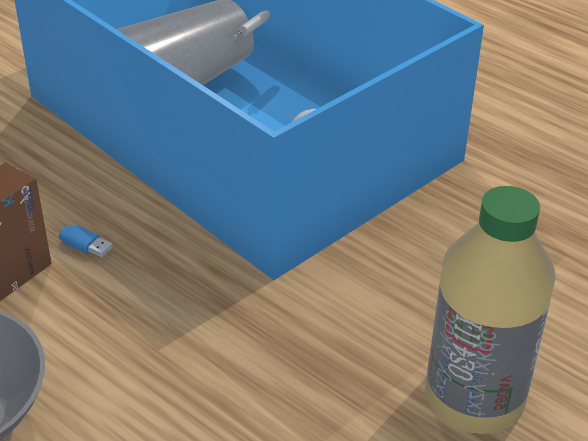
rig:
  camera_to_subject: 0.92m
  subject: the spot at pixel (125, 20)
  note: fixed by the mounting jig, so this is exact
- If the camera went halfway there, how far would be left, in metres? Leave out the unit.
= 0.46
